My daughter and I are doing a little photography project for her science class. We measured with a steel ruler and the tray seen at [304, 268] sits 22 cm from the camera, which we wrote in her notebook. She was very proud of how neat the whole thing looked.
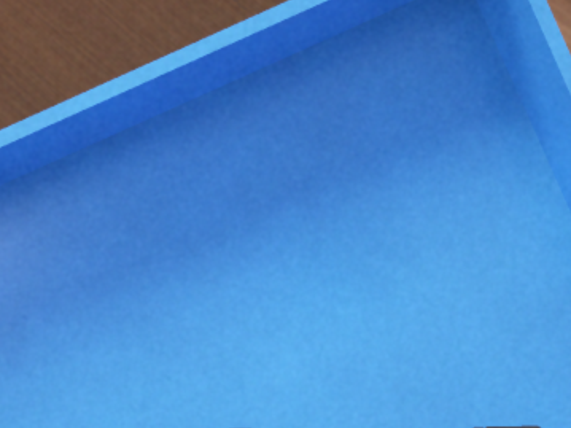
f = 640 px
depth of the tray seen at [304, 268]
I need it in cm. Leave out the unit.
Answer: 22
